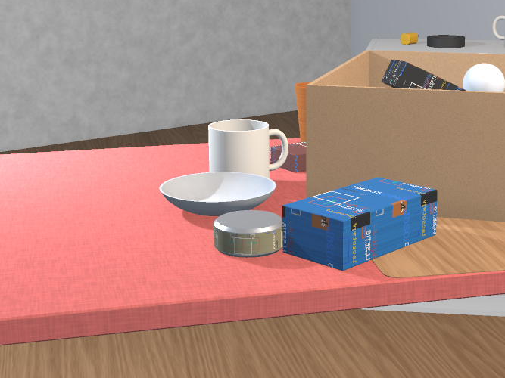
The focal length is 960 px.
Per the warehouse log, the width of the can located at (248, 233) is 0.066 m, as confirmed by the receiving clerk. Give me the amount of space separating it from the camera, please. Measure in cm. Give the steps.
Real span ~ 6.6 cm (your figure)
Endpoints: (213, 233), (282, 233)
Span in pixels = 282 - 213 = 69 px
Depth = focal length * real span / span in pixels = 960 * 6.6 / 69 = 91.8 cm
